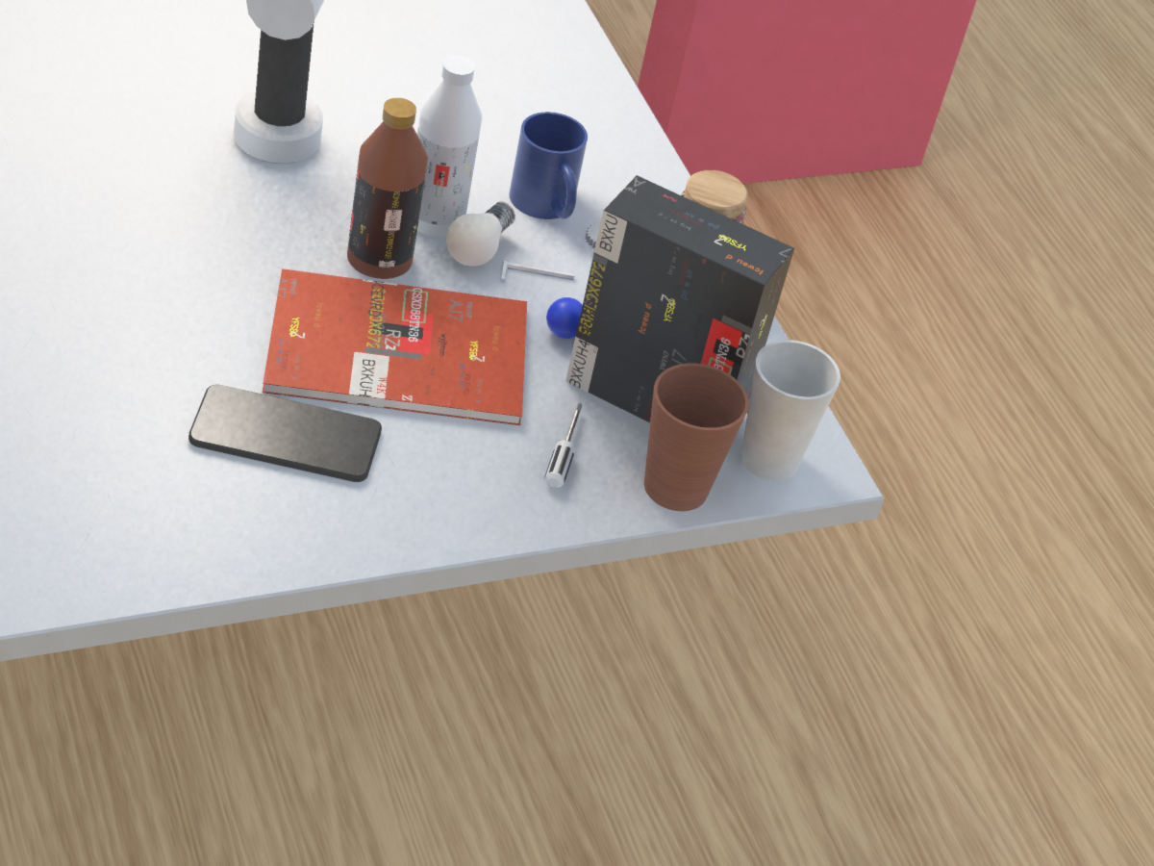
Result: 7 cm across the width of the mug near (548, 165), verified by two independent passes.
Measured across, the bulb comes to 5 cm.
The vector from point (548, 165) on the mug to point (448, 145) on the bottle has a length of 13 cm.
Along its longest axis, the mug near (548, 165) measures 12 cm.
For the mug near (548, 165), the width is 7 cm.
